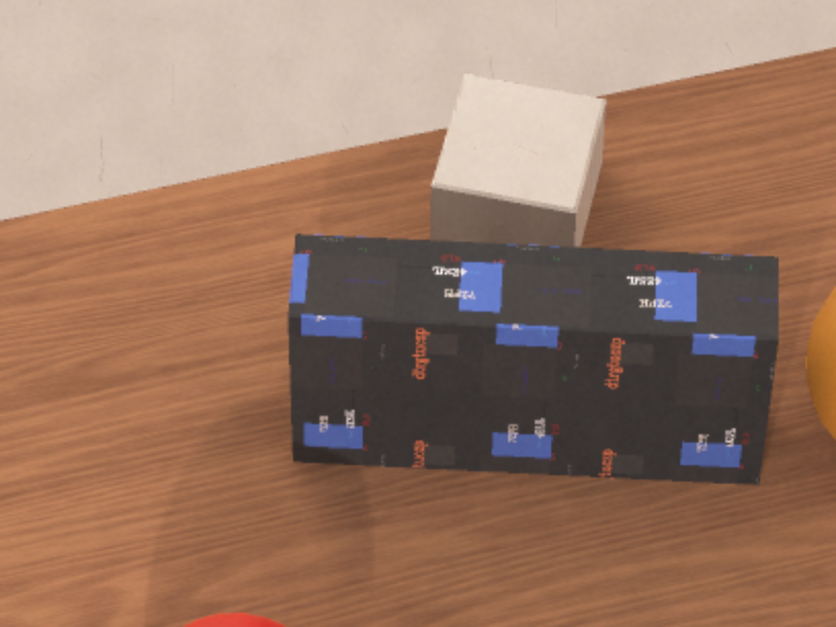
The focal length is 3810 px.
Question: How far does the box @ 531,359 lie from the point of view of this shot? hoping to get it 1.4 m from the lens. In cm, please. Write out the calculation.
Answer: Real size ≈ 16.8 cm
Endpoints: (290, 347), (773, 371)
Apparent size = √((773 − 290)² + (371 − 347)²) = 484 px
Depth = focal length × real size ÷ apparent size = 3810 × 16.8 ÷ 484 = 132.2 cm
